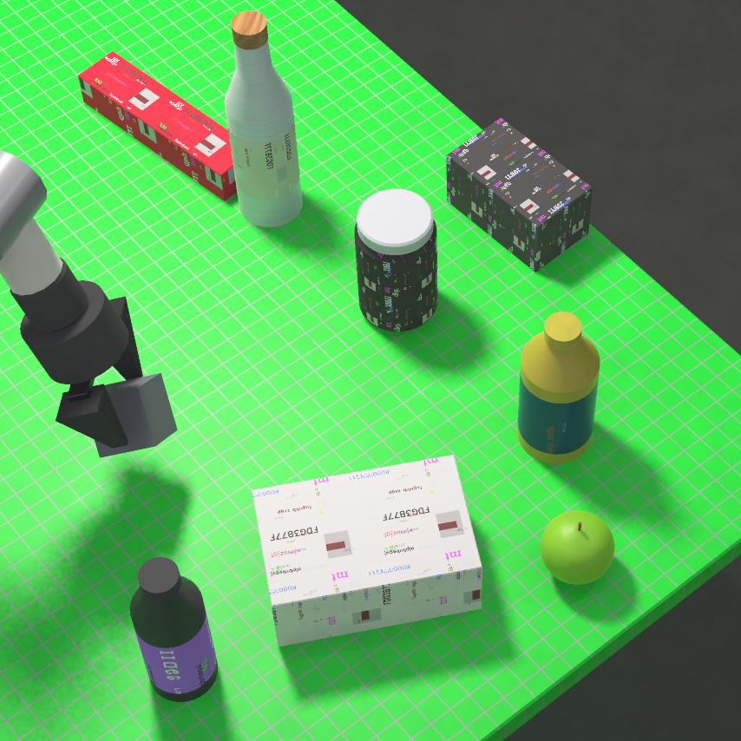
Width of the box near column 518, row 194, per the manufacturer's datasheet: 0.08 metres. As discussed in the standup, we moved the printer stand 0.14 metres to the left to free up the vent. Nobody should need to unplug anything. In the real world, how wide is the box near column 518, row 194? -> 0.08 metres
